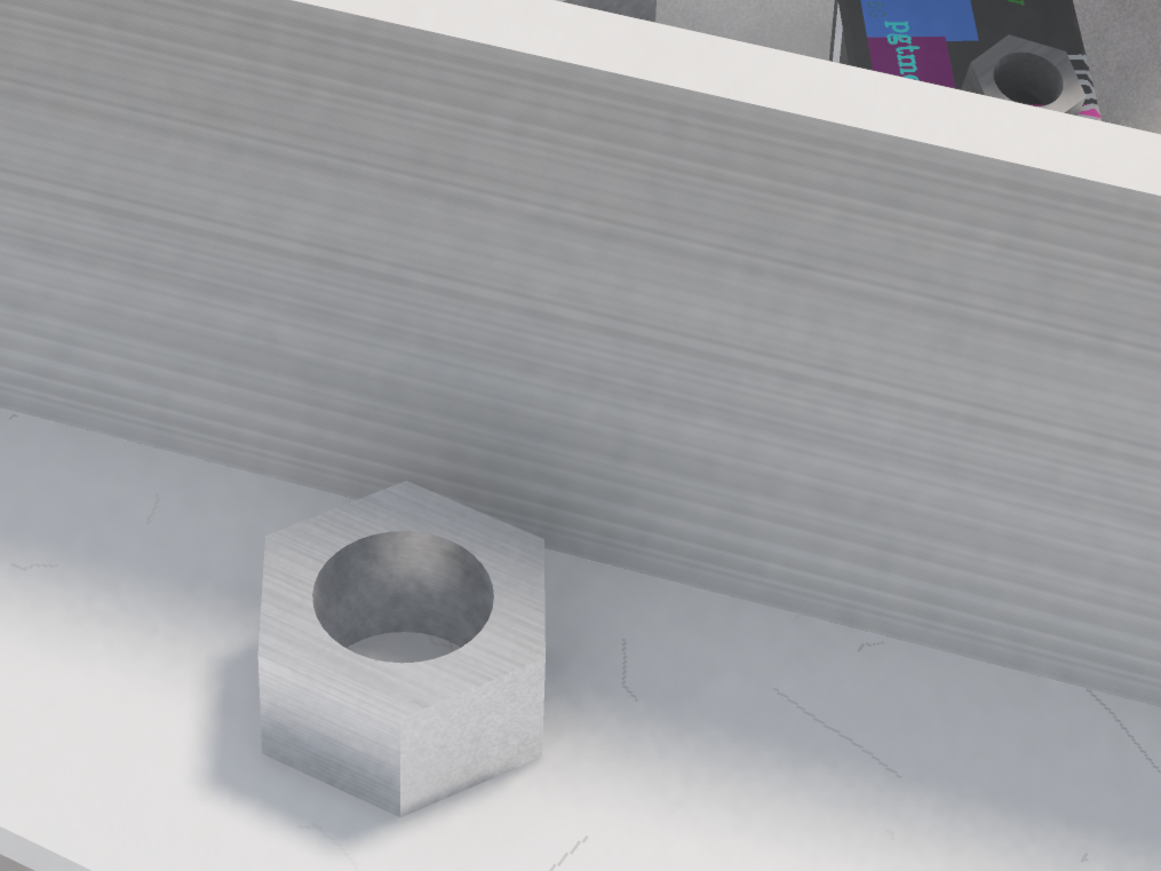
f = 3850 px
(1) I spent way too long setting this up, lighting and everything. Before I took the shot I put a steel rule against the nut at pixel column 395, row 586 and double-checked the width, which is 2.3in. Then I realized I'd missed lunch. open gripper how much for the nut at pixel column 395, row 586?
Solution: 2.3in
